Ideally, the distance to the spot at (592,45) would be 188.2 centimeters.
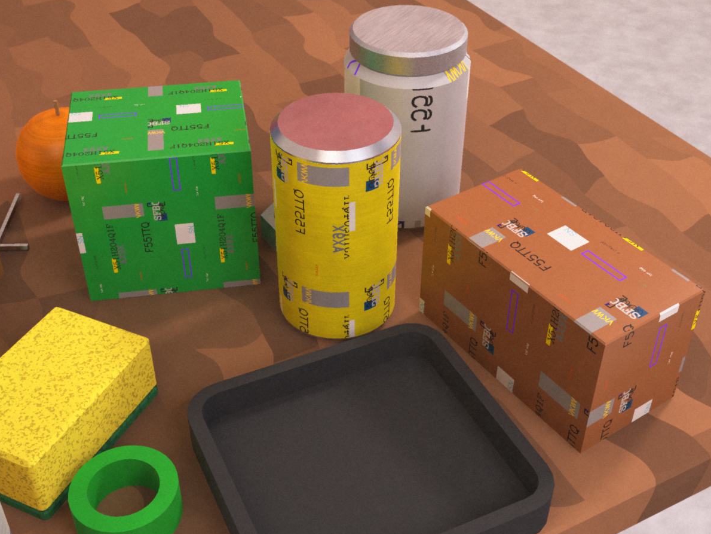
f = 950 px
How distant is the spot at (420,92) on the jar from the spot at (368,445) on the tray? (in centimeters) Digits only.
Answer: 20.4
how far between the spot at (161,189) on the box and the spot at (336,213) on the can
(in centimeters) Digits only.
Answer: 10.6
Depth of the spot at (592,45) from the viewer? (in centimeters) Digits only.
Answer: 280.2
